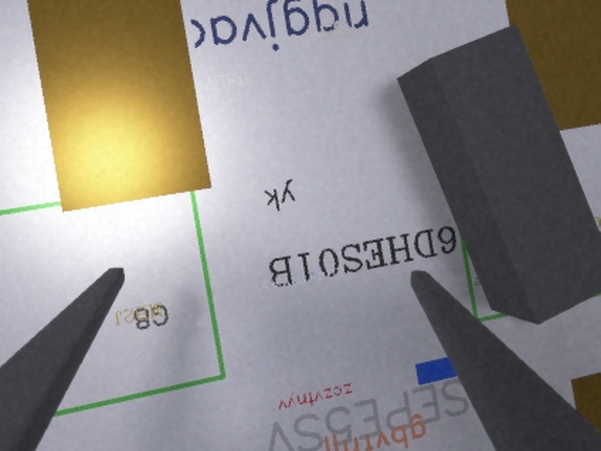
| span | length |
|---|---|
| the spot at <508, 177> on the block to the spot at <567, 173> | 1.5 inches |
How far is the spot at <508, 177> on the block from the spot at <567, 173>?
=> 1.5 inches
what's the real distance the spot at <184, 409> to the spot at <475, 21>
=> about 12.2 inches
